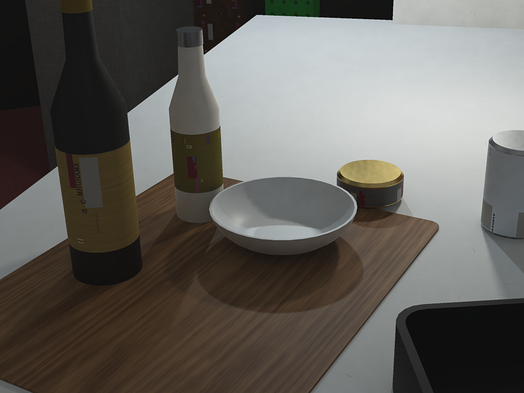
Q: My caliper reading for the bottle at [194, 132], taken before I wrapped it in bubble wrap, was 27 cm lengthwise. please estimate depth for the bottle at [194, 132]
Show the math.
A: Physical span = 27.0 cm (as stated)
Edges: (188, 26), (202, 222)
Span in pixels = sqrt((202 - 188)^2 + (222 - 26)^2) = 196 px
Focal length ≈ 810 px
Distance from the camera = focal length * physical span / span in pixels = 810 * 27.0 / 196 = 111.6 cm
